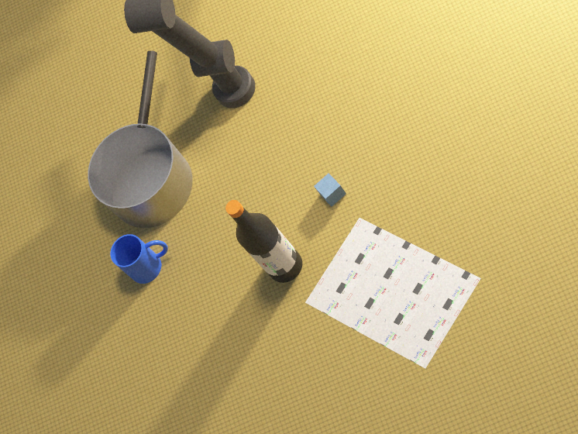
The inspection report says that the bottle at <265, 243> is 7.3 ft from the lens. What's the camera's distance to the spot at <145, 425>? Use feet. 7.7
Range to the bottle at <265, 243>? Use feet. 7.3
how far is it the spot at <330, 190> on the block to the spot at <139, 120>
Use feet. 1.2
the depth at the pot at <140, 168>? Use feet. 8.3
